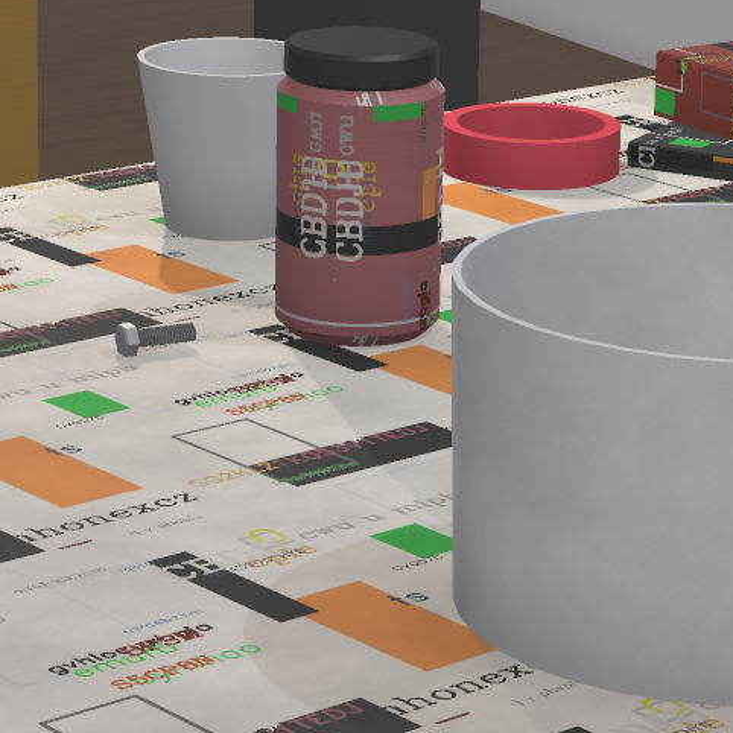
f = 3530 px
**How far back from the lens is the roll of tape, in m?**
around 1.75 metres

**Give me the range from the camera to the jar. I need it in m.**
around 1.47 metres

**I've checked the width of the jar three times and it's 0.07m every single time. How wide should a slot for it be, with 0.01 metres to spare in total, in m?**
0.08 metres

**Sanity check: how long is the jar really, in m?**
around 0.14 metres

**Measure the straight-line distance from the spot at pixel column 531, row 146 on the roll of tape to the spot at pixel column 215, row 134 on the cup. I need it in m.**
around 0.2 metres

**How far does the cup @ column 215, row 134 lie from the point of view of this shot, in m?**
around 1.65 metres

